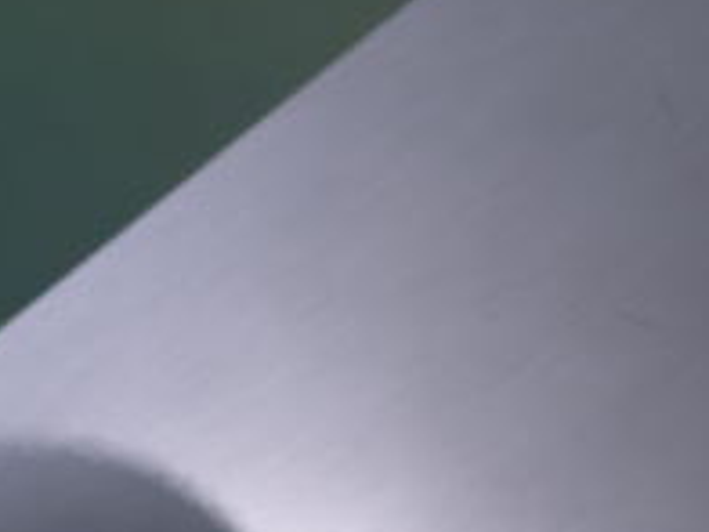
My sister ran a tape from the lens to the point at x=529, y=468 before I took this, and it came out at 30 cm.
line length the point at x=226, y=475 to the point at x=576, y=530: 7 cm
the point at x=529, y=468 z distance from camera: 30 cm
